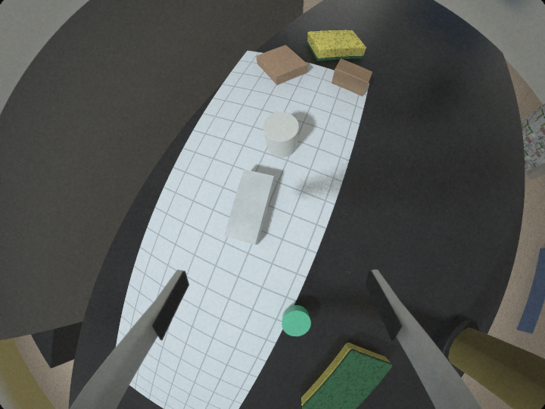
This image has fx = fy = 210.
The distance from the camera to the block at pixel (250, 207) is 23.5 cm.
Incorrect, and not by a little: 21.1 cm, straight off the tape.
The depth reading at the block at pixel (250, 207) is 21.1 cm.
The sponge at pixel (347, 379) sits 16.3 cm from the camera.
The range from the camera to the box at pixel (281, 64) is 24.6 cm.
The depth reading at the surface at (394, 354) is 18.3 cm.
